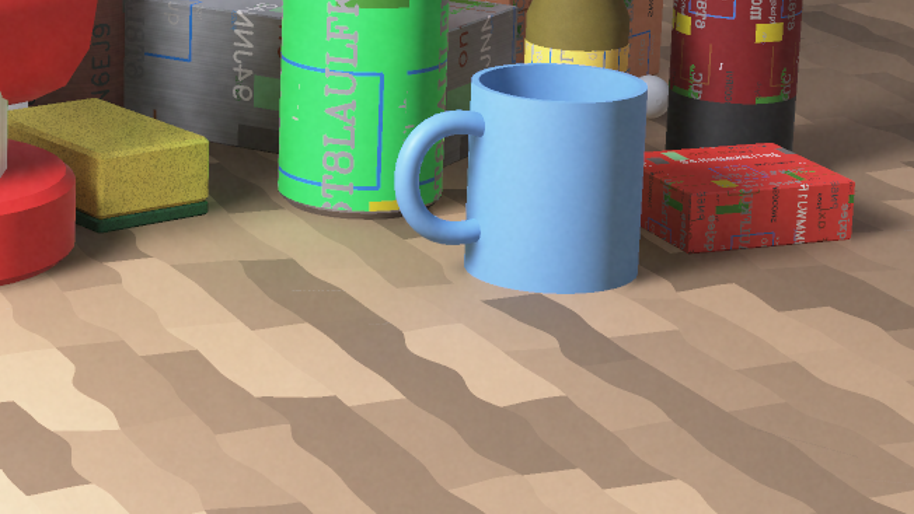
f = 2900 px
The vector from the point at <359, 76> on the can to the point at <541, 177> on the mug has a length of 12.4cm.
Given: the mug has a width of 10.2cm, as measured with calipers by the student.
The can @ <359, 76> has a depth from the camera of 126.3cm.
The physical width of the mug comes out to 10.2cm.
